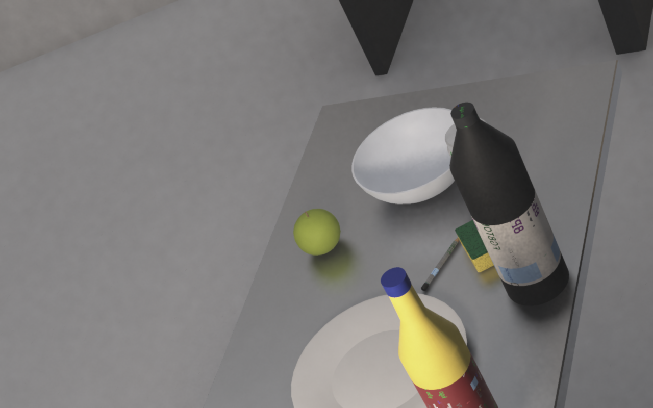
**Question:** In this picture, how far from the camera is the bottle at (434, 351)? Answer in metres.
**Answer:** 1.51 m

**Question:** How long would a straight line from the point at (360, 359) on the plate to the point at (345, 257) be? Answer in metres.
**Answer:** 0.22 m

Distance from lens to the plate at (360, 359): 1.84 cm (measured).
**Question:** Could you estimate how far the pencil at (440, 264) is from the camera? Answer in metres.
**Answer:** 1.91 m

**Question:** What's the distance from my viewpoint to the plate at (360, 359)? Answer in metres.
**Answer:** Roughly 1.84 m. The 1.84 cm figure must have the wrong number or unit.

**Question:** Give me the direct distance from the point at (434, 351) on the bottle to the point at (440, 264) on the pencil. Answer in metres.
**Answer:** 0.41 m

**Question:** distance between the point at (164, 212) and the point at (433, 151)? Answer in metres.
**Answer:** 1.41 m

